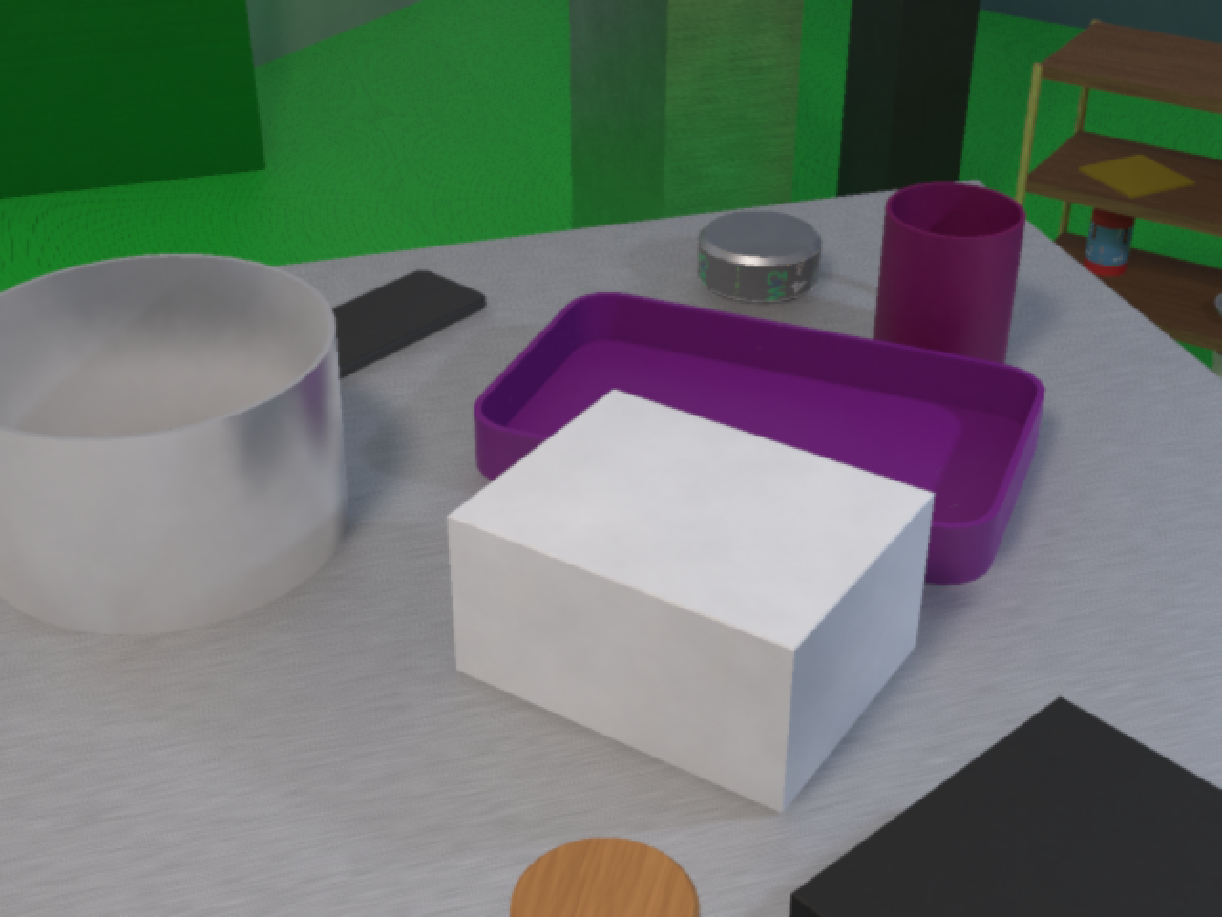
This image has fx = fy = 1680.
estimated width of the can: 8.3 centimeters
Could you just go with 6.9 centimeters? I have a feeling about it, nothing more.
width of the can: 8.3 centimeters
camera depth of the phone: 110.8 centimeters
